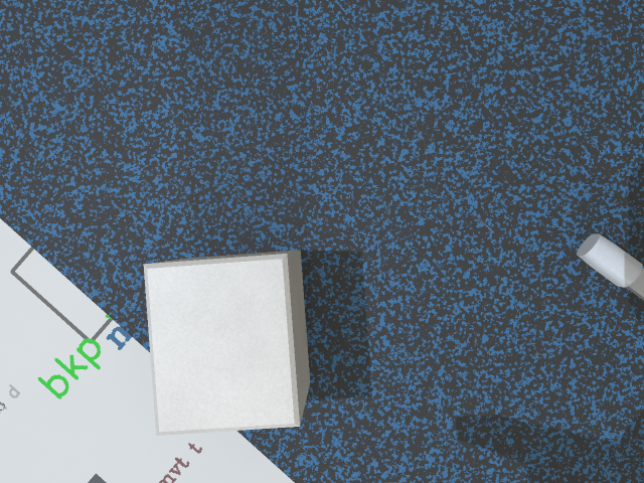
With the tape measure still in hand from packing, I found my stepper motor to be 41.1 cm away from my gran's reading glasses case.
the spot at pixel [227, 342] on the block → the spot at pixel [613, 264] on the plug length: 13.5 cm
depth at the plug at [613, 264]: 21.8 cm
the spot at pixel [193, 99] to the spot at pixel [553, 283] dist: 15 cm
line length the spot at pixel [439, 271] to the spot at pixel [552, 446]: 7.6 cm
